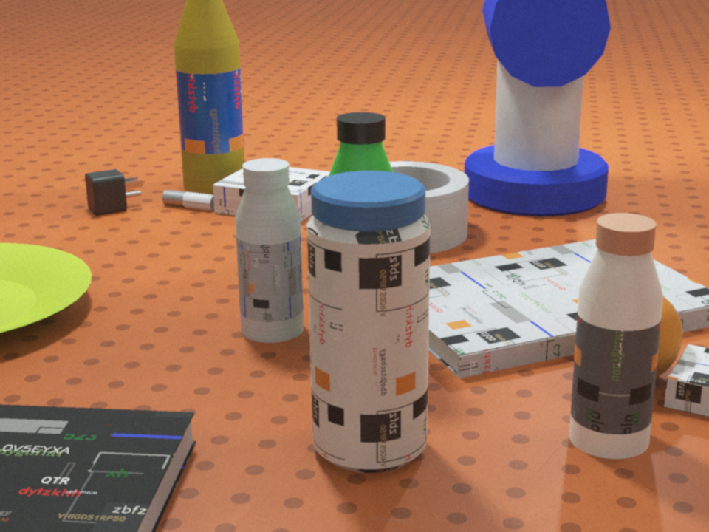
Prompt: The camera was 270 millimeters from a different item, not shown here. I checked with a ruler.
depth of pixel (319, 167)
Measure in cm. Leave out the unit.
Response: 114.4

